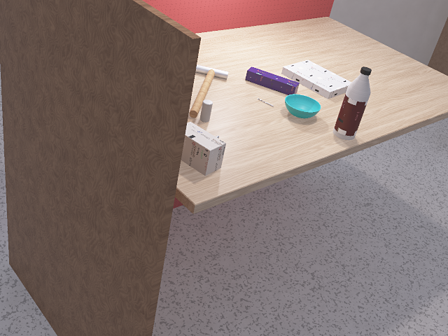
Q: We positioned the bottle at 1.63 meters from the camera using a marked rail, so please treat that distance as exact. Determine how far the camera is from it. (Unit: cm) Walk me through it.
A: Distance from the camera = 163.0 cm (as stated)
Answer: 163.0 cm
